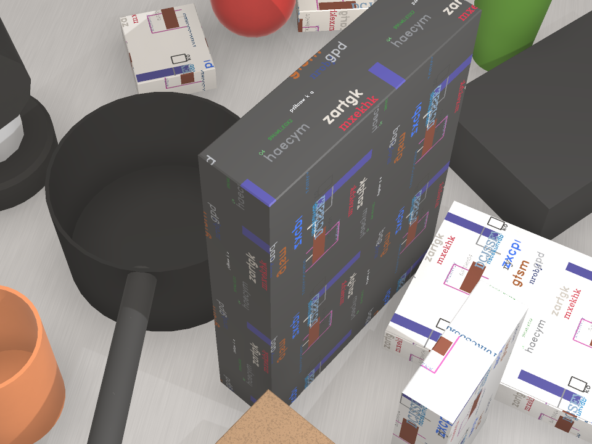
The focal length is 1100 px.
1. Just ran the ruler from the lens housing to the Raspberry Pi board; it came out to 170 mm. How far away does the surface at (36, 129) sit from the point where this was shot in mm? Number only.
941
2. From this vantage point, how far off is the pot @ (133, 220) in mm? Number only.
928
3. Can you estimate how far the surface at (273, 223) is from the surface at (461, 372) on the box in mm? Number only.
151
